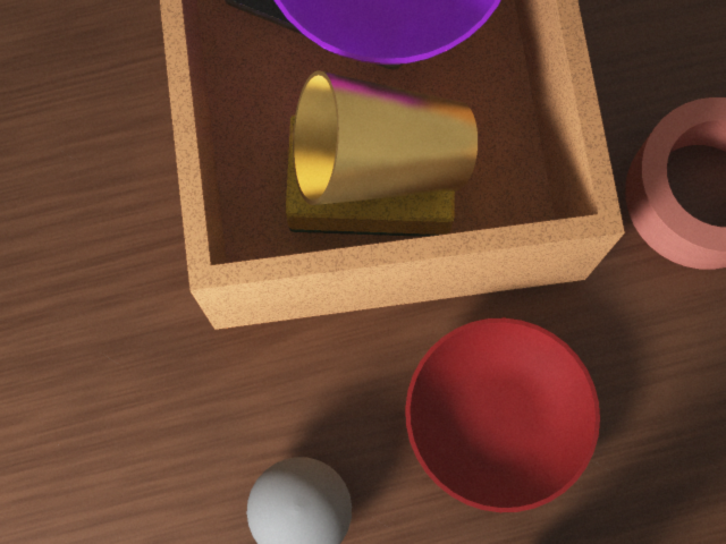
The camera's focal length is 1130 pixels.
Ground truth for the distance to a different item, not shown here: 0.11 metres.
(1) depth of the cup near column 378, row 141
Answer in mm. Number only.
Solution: 676
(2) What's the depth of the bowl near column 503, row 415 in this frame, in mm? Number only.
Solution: 763
